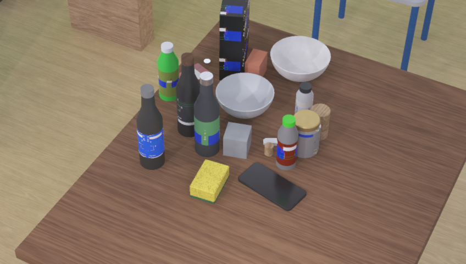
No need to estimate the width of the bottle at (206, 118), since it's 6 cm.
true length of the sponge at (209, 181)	10 cm
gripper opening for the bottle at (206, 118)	6 cm
